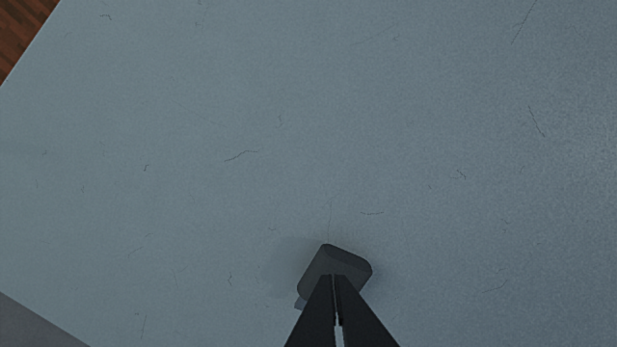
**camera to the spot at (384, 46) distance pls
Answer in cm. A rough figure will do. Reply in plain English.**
About 16 cm.

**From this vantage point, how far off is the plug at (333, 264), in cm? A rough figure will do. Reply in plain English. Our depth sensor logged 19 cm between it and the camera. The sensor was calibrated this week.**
19 cm.

